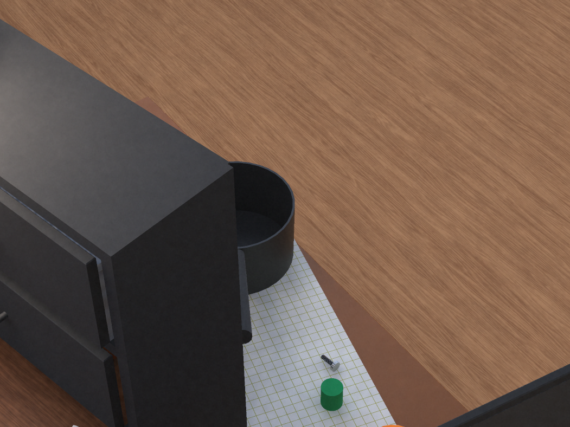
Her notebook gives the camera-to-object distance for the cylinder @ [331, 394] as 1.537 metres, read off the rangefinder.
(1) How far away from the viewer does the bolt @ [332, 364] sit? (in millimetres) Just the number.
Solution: 1592
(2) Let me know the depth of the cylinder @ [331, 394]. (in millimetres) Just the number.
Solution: 1537
